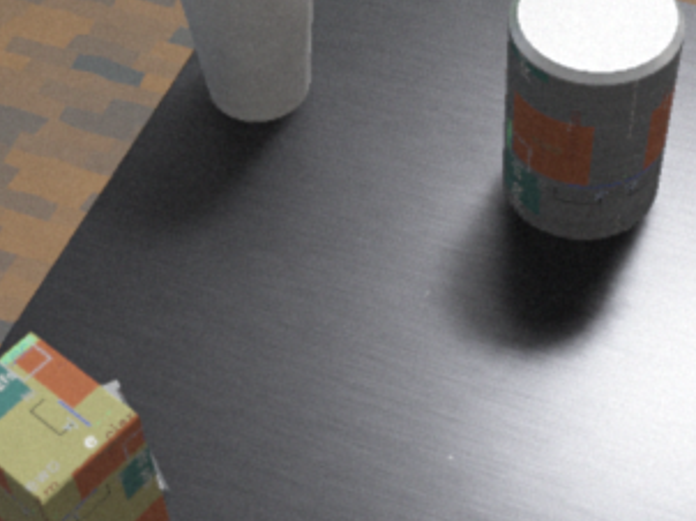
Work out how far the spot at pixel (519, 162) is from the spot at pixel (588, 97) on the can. Around 6.6 cm
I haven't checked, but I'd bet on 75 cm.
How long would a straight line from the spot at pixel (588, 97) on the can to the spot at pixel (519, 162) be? Around 6.6 cm
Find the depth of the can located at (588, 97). Around 65 cm
